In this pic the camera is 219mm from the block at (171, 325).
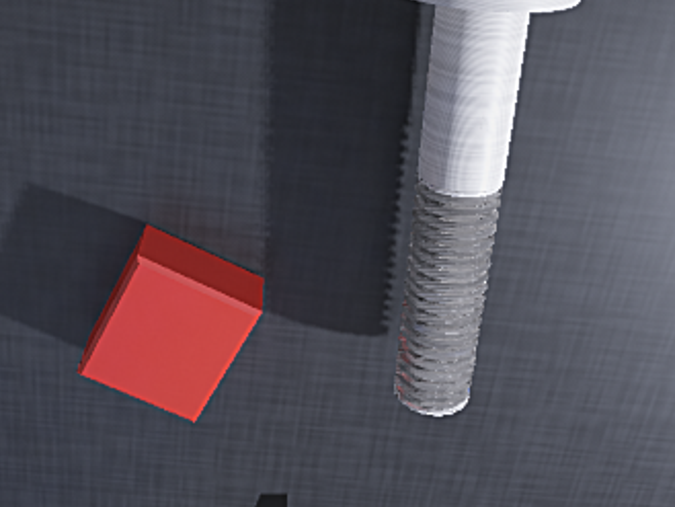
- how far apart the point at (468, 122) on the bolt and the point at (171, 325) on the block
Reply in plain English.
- It comes to 88mm.
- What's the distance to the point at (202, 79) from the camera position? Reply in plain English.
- It's 209mm away.
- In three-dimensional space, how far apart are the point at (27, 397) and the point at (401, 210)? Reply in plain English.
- It comes to 120mm.
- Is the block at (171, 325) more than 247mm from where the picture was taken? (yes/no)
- no
